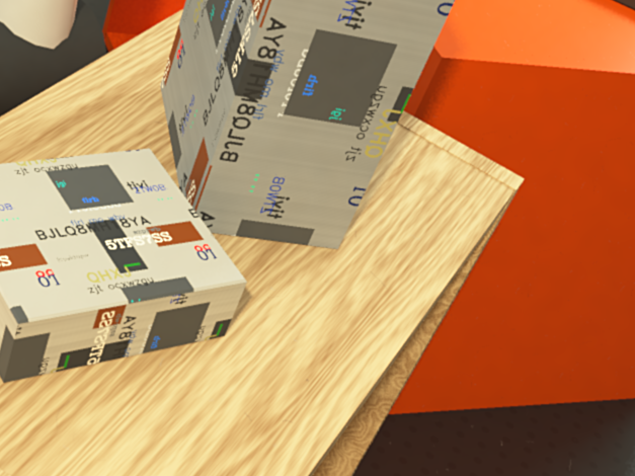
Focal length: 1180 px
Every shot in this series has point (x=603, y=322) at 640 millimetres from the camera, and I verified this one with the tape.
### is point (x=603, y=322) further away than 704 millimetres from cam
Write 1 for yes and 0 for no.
0

